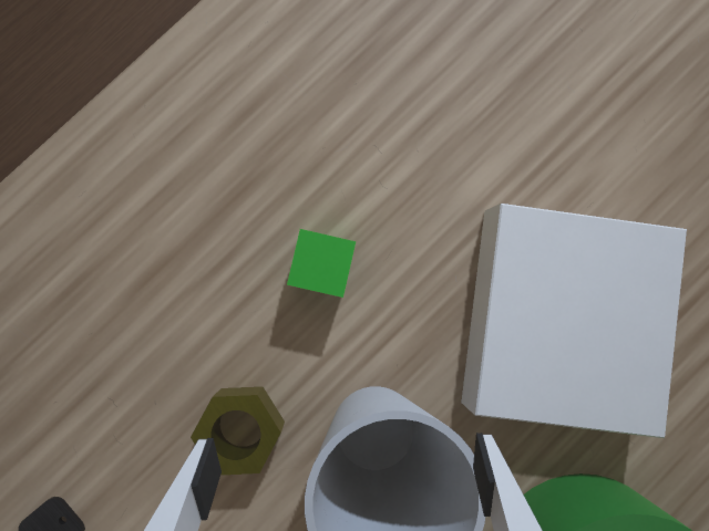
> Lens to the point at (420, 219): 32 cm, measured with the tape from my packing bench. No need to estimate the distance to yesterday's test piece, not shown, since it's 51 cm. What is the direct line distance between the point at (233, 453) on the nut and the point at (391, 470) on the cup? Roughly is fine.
10 cm
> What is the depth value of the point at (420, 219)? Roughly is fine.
32 cm
